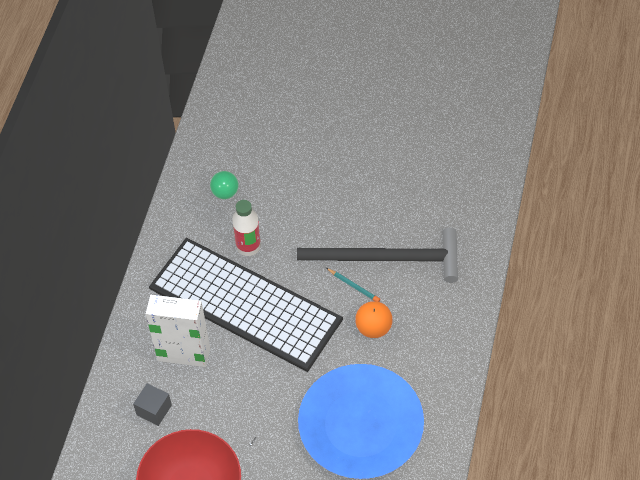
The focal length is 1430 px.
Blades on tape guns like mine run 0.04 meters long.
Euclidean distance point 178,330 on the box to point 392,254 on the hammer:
0.46 meters
